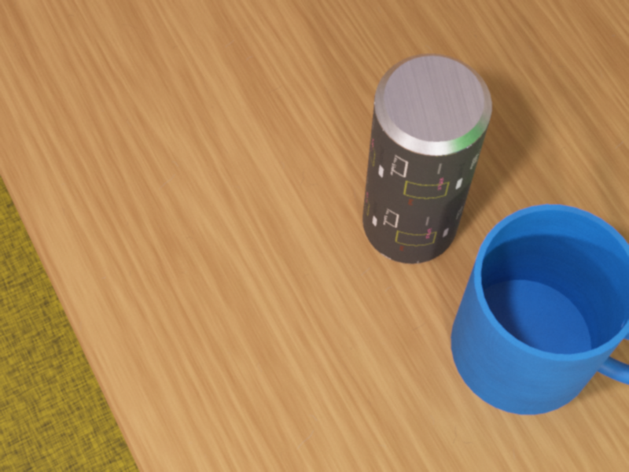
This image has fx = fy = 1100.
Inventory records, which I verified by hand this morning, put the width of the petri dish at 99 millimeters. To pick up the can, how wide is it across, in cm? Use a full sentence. Width-wise, the can comes in at 5.1 centimetres.
